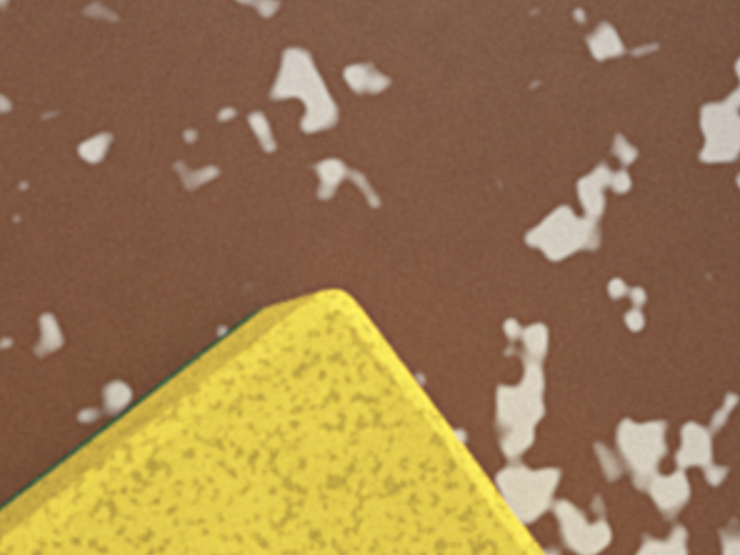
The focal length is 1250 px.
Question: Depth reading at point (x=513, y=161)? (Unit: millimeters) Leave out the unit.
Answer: 168

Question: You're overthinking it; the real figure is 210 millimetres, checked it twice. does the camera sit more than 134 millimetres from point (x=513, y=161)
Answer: Yes.

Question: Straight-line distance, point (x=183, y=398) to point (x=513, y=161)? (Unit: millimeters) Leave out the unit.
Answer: 84

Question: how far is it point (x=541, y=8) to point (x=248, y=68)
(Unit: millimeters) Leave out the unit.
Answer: 51

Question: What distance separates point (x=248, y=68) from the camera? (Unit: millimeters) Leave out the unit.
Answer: 199

